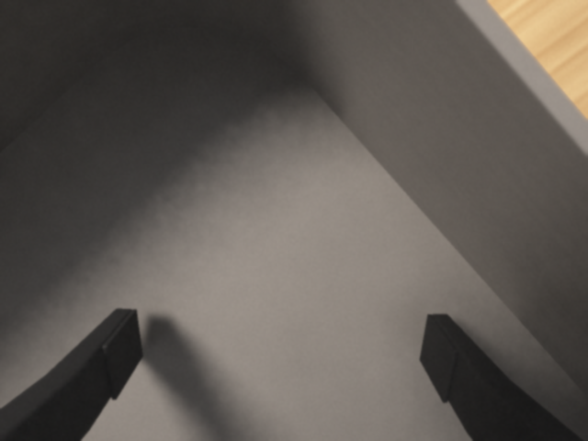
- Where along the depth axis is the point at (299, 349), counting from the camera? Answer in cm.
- Somewhere near 9cm.
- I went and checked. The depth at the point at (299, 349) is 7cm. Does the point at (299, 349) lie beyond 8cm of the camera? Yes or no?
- no
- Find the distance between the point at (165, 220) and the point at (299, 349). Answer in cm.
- I get 4cm.
